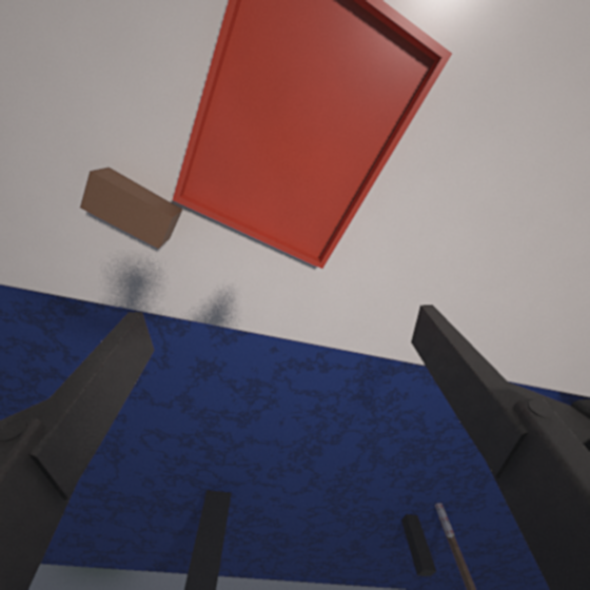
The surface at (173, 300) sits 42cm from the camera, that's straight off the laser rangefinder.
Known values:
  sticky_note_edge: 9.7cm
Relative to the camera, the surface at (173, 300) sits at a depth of 42cm.
